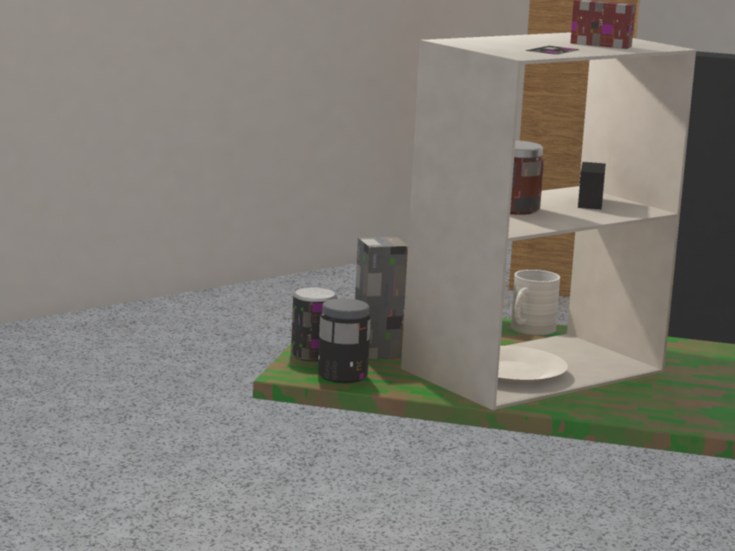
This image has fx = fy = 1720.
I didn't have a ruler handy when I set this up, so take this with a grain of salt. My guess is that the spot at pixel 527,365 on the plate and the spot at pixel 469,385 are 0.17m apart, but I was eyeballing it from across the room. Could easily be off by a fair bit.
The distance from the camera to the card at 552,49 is 2.67m.
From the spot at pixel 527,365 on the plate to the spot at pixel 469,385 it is 0.19m.
